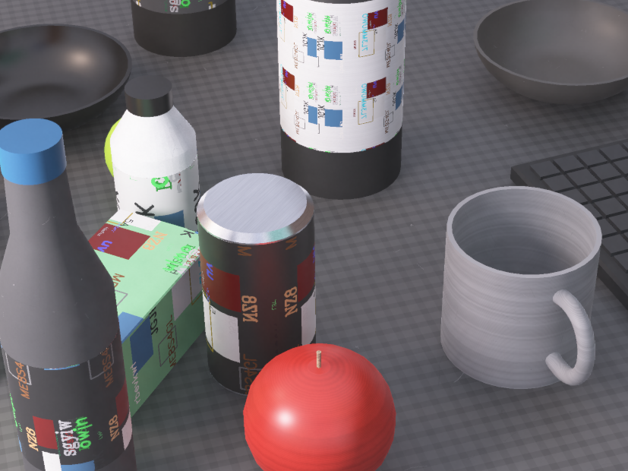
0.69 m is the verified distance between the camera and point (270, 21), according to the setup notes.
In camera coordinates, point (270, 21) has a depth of 0.69 m.
